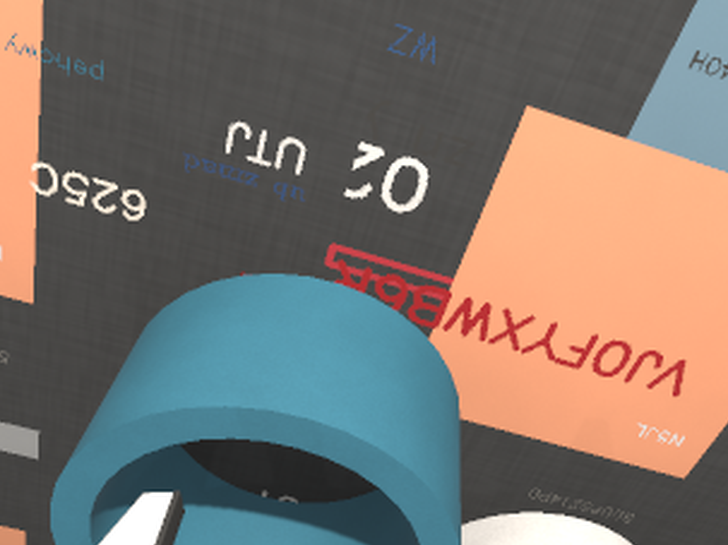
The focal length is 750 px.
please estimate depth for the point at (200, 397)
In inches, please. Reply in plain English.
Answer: 5.9 inches or so.
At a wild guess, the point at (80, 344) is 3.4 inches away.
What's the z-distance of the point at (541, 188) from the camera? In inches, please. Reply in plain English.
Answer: Close to 6.6 inches.
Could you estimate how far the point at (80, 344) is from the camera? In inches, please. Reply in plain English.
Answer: Maybe 8.1 inches.
